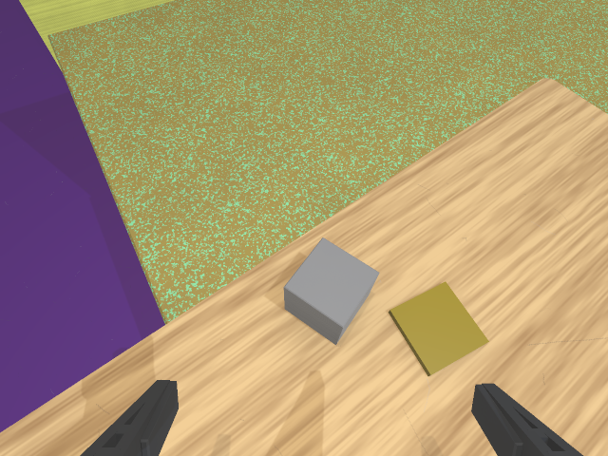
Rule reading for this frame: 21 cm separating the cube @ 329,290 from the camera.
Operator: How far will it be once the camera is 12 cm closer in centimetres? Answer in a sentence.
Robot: Going by the figure you gave, it's 9 cm.
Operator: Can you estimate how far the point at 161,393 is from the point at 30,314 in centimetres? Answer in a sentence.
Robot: Going straight from the point at 30,314 to the point at 161,393 covers 95 cm.
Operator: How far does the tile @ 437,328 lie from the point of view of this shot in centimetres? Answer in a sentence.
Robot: The distance from the camera to the tile @ 437,328 is 23 cm.
